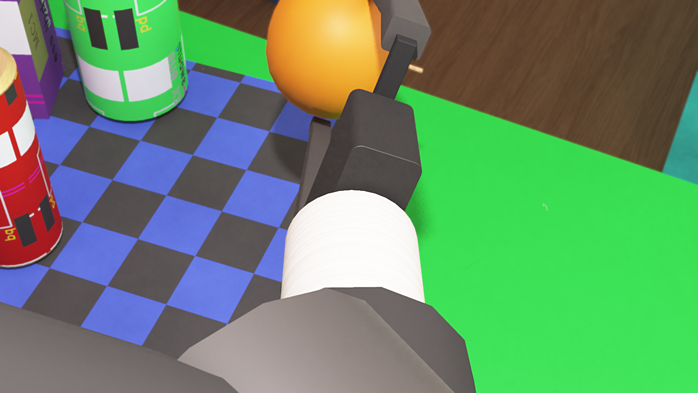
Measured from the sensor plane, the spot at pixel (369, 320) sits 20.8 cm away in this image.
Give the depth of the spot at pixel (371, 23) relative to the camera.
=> 39.1 cm.
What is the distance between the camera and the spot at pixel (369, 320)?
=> 20.8 cm.
